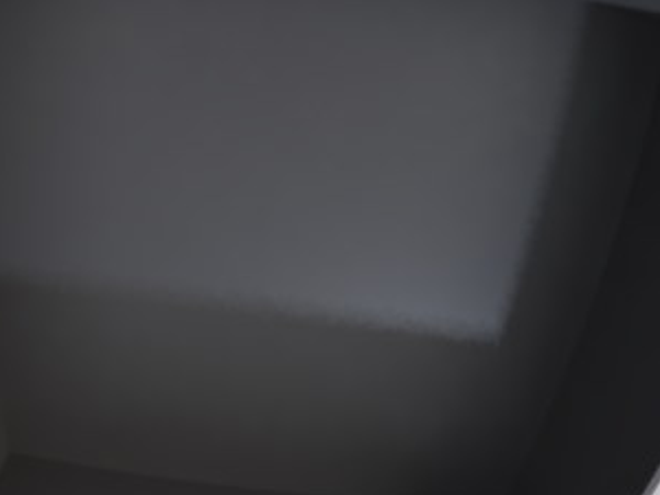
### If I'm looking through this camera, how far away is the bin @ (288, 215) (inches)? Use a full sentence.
Measured from the camera, the bin @ (288, 215) is 8.5 inches away.

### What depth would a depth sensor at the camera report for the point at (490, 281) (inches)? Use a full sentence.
The camera sees the point at (490, 281) at a depth of 9 inches.

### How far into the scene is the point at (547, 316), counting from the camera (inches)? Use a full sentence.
The range from the camera to the point at (547, 316) is 9.3 inches.

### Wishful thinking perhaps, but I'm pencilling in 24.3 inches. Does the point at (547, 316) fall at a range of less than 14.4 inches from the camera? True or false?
True

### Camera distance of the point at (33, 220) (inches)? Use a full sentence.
The depth of the point at (33, 220) is 8.2 inches.

